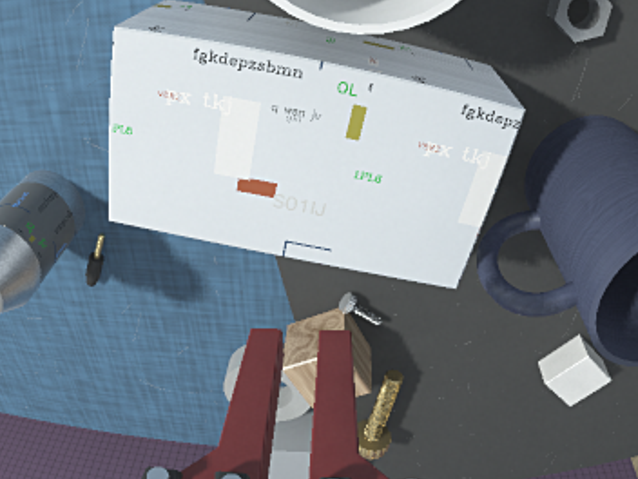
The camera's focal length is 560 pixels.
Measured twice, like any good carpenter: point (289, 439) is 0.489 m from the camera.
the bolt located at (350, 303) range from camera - 0.429 m
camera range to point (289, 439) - 0.489 m
